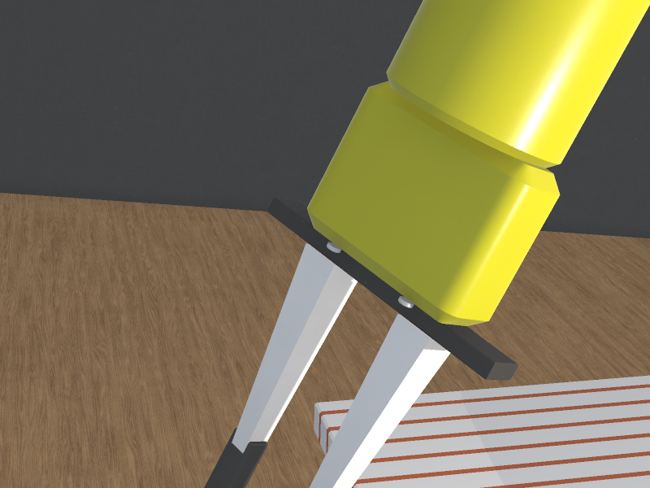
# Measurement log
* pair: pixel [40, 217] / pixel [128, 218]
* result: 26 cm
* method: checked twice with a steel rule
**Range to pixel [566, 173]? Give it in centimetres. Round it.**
Depth: 345 cm.

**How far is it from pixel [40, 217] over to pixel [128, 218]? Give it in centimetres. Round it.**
Using the given value, 26 cm.

